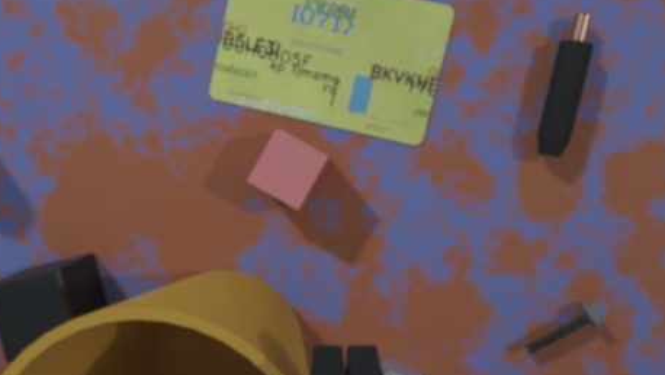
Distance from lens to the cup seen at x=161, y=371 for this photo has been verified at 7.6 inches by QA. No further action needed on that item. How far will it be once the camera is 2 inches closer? 5.6 inches
